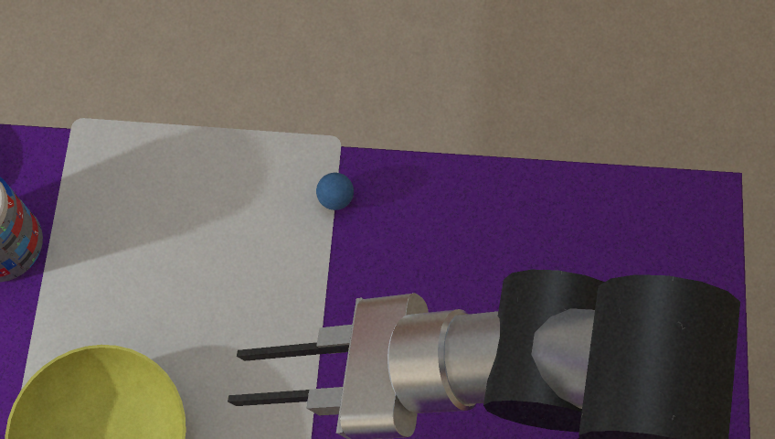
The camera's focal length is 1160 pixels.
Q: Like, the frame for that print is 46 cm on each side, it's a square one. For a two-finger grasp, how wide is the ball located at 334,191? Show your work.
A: Depth ≈ 121.0 cm
Endpoints: (316, 191), (353, 191)
Size in pixels = 353 - 316 = 37 px
True size = depth · size in pixels / focal length = 121.0 · 37 / 1160 = 3.9 cm
